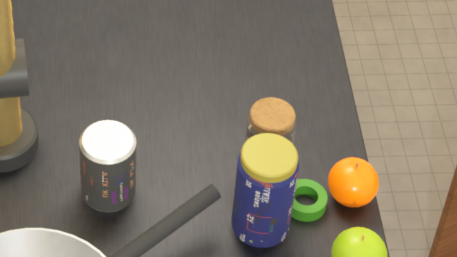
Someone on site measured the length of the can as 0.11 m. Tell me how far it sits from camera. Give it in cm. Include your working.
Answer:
Physical size = 11.0 cm (as stated)
Edge pixels: (107, 120), (107, 211)
Apparent size = 211 − 120 = 91 px
Focal length ≈ 1200 px
Distance from the camera = focal length × physical size / apparent size = 1200 × 11.0 / 91 = 145.1 cm
